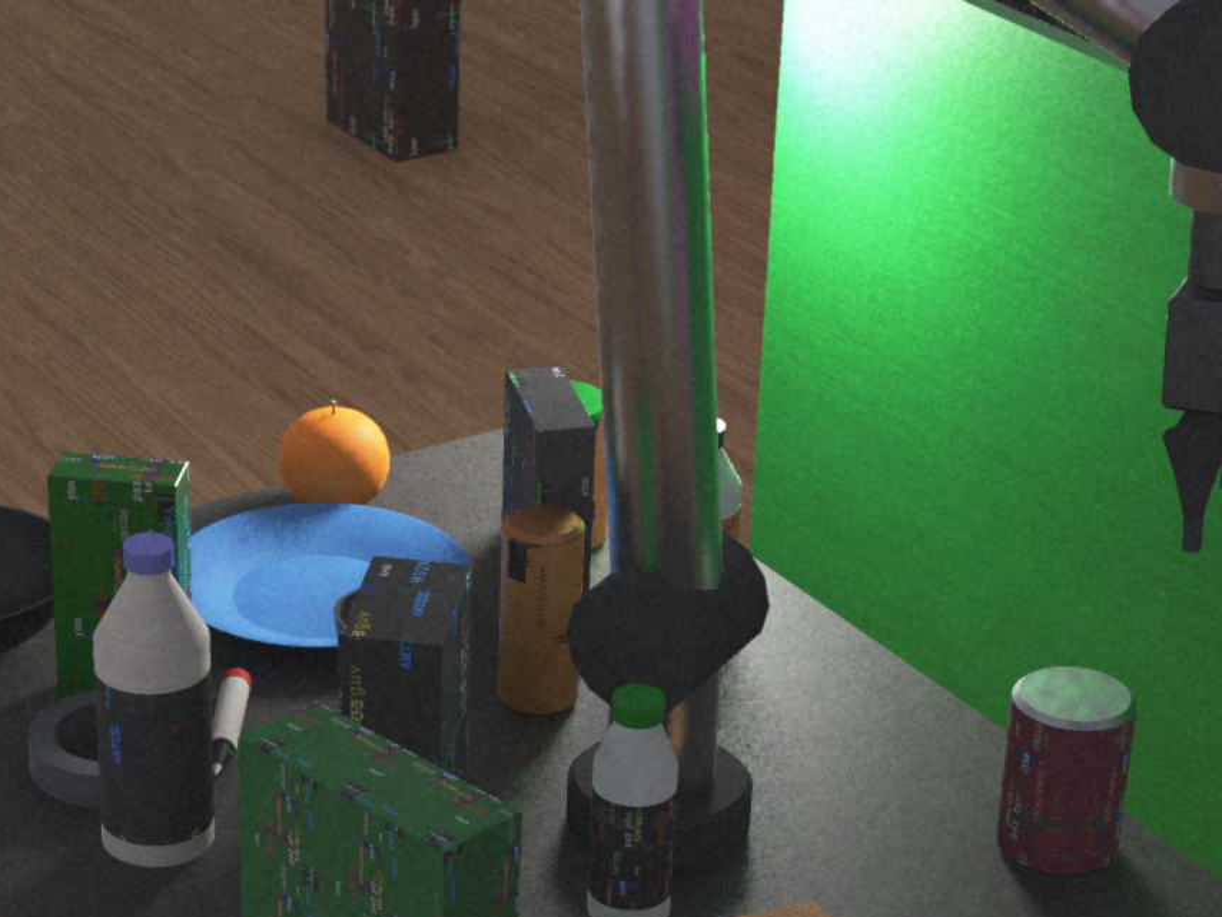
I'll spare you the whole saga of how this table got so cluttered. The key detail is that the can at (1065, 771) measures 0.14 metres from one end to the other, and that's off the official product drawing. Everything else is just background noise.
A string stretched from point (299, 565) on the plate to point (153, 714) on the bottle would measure 0.45 metres.
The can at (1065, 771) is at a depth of 2.17 metres.
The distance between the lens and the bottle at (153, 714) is 2.16 metres.
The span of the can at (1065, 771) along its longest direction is 0.14 metres.
